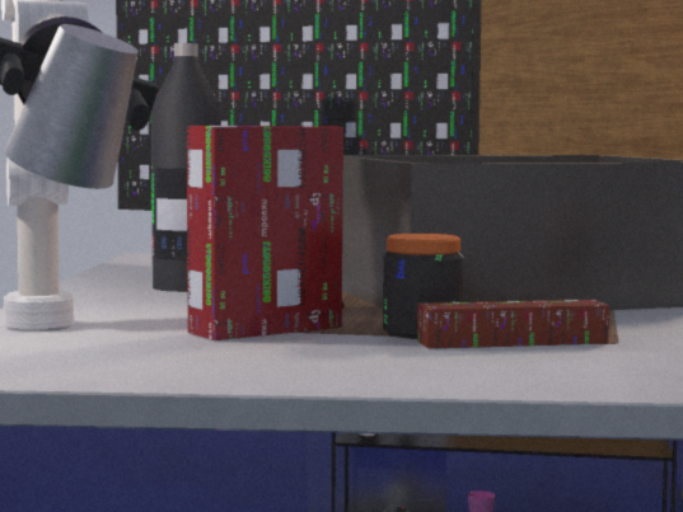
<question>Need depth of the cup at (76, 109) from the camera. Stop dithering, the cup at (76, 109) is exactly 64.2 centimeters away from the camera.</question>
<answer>64.2 centimeters</answer>
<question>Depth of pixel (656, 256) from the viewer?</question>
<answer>108.8 centimeters</answer>
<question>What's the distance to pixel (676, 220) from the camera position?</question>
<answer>109 centimeters</answer>
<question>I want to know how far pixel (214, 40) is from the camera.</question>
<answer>137.3 centimeters</answer>
